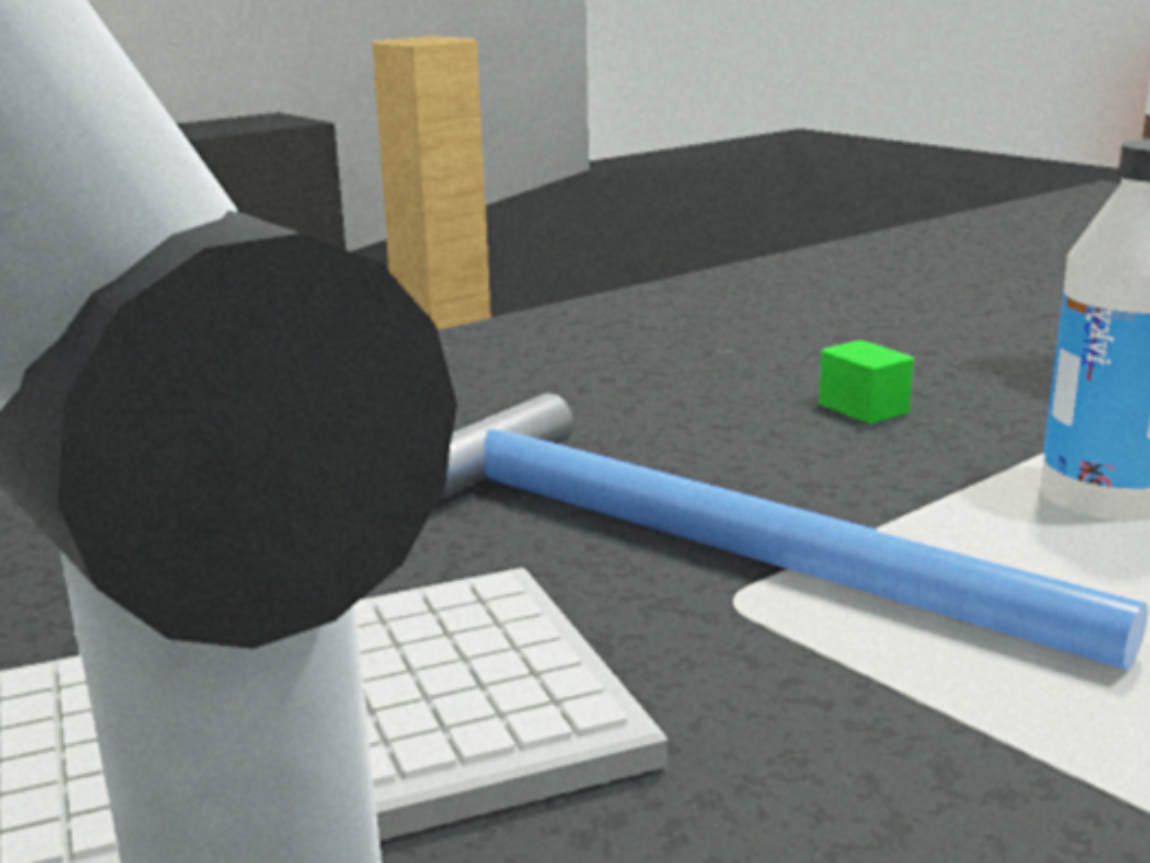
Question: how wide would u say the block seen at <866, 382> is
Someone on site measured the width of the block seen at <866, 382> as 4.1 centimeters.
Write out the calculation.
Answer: Actual size ≈ 4.1 cm (your figure)
No estimate is needed, so the answer is 4.1 cm.
